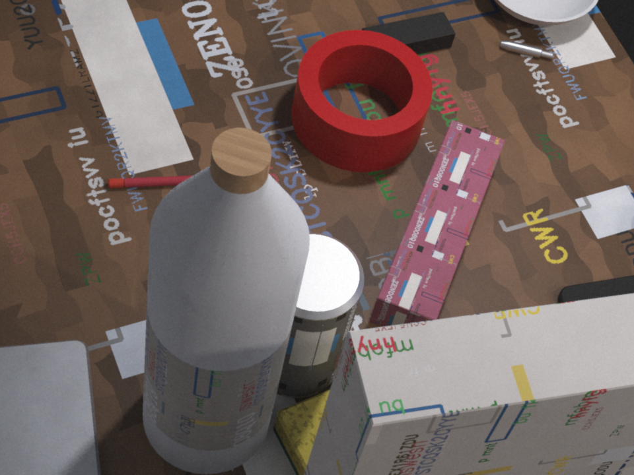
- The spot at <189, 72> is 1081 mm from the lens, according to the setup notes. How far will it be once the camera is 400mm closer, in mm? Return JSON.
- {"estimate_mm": 681}
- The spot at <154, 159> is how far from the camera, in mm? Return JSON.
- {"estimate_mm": 1029}
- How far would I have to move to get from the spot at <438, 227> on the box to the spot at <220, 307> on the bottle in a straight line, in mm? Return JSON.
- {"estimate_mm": 319}
